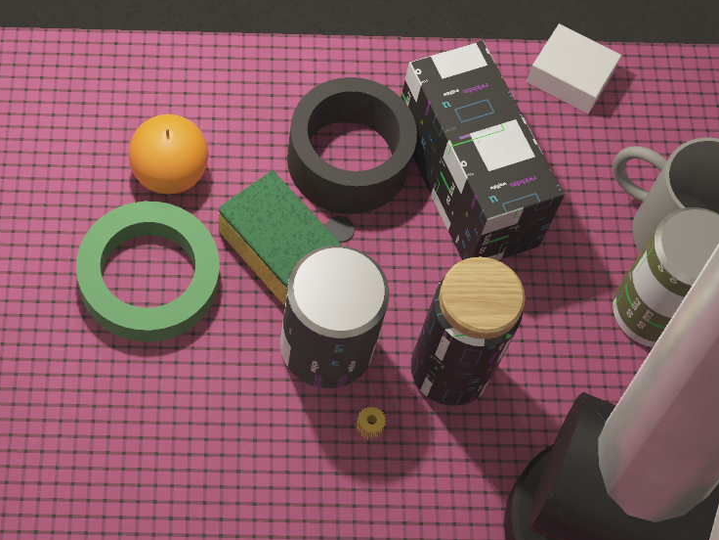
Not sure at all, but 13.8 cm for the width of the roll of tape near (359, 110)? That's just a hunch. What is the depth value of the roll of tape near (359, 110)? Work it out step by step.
Actual size: about 10.0 cm
Edge pixels: (290, 130), (410, 160)
Size in the image = sqrt((410 - 290)^2 + (160 - 130)^2) = 124 px
Focal length: about 1390 px
Distance = focal length * actual size / size in the image = 1390 * 10.0 / 124 = 112.1 cm
